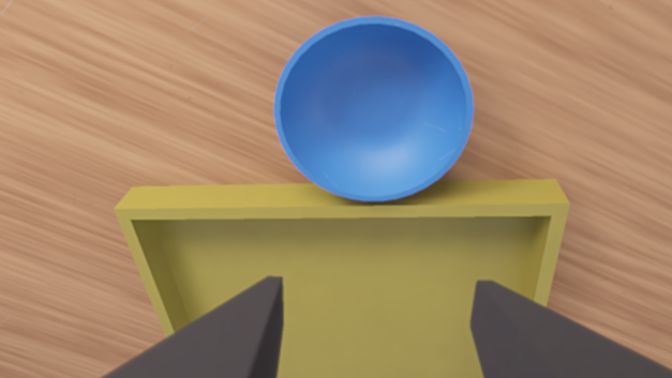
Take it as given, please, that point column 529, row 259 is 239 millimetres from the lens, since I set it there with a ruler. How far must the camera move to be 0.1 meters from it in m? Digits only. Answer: 0.139
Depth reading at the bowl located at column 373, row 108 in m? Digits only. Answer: 0.204
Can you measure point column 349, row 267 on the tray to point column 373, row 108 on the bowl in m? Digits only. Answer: 0.095
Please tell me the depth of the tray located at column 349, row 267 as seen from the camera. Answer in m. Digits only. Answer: 0.257
